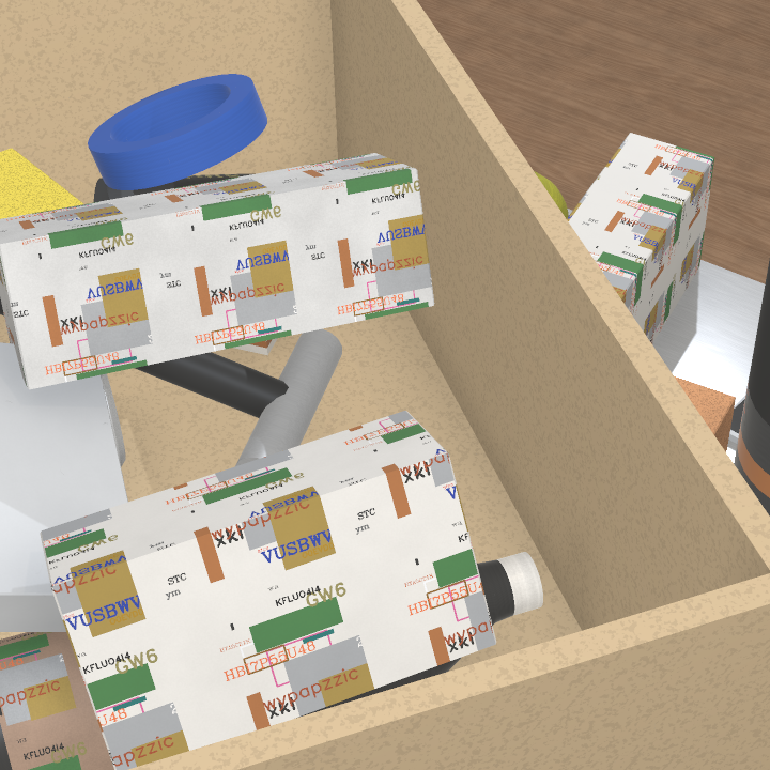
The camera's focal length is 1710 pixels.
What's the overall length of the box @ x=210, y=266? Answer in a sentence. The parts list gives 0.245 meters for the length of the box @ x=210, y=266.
The true length of the box @ x=210, y=266, not its pixel size, is 0.245 meters.
